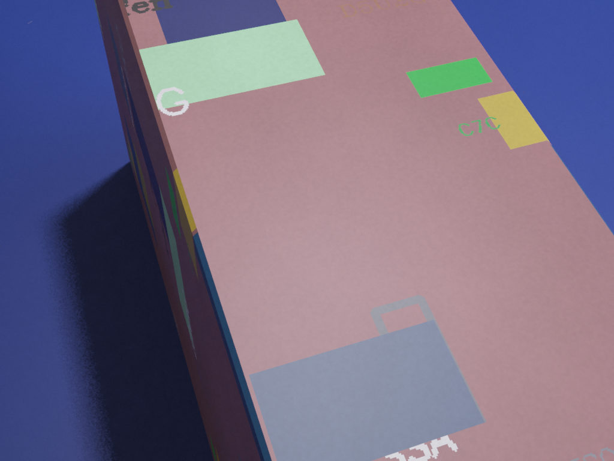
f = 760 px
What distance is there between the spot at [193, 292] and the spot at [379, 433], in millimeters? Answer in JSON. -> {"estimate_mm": 60}
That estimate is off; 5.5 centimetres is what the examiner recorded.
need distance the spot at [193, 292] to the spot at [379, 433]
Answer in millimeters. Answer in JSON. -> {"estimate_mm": 55}
